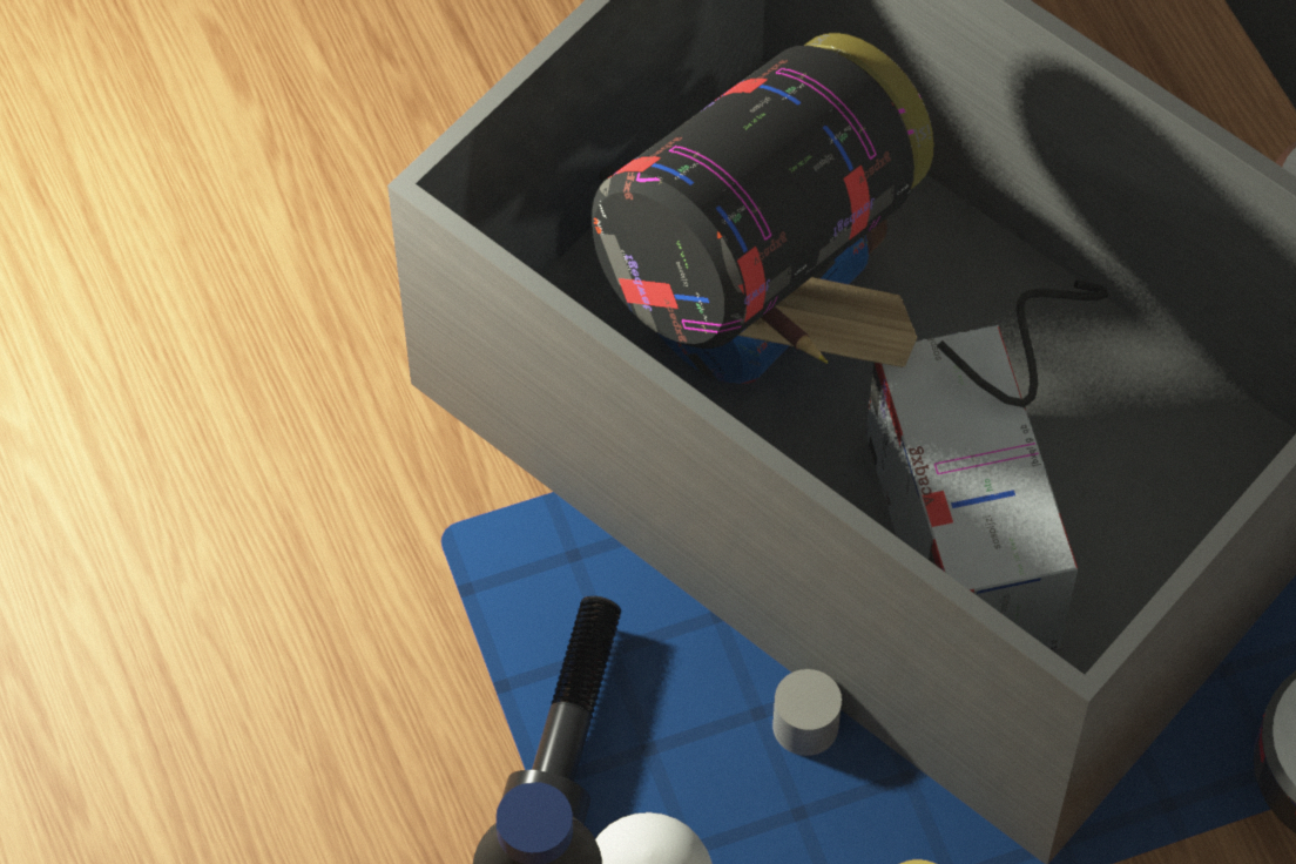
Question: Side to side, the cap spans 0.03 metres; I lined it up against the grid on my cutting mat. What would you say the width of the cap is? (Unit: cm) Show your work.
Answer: Real span = 3.0 cm (your figure)
There's nothing to calculate: the width is 3.0 cm.
